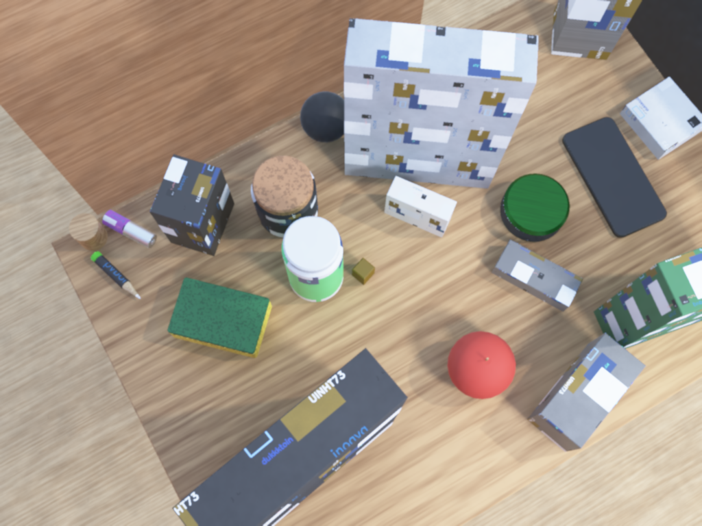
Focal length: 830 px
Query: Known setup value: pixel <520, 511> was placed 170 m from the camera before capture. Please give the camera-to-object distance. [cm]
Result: 170 m can't be right. It looks like about 172.3 cm.
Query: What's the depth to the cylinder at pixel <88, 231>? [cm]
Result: 103.5 cm
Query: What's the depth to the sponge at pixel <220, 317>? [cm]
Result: 101.2 cm
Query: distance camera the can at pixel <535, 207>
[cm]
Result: 105.5 cm
